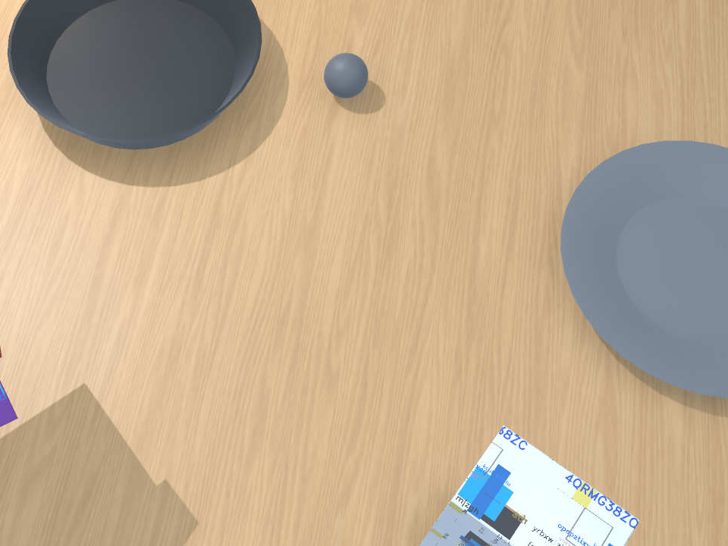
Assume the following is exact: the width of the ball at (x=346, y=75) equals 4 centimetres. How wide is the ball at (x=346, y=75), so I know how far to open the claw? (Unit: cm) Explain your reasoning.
True span = 4.0 cm (as stated)
Answer: 4.0 cm
